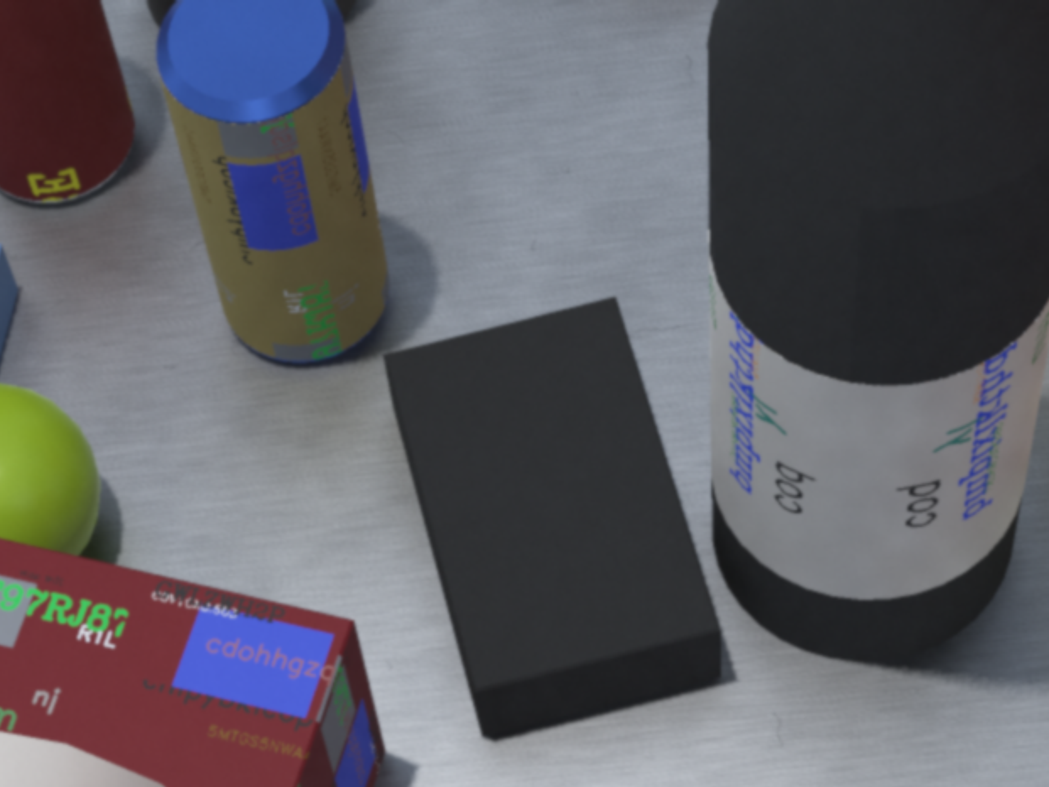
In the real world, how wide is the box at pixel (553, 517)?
7.3 cm.
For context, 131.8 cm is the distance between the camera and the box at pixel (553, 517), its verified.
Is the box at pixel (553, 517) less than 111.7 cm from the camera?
No.
